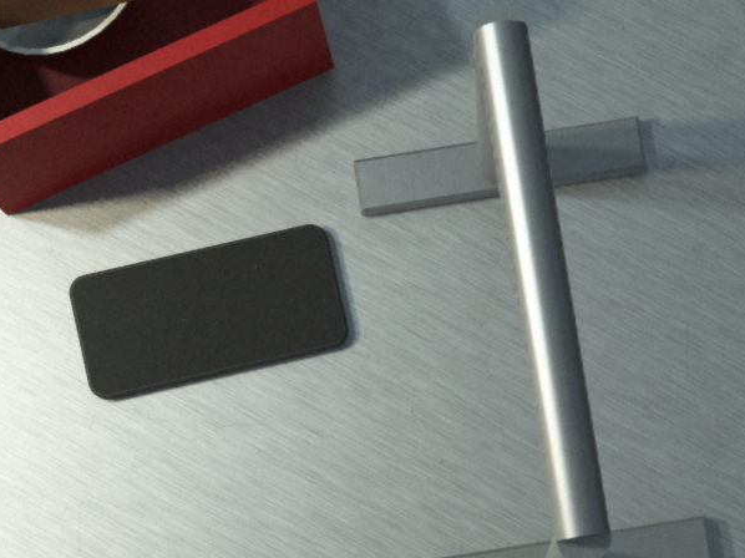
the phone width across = 7cm
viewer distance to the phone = 117cm
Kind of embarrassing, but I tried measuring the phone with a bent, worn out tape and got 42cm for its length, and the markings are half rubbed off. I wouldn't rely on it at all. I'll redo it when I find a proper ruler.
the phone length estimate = 14cm
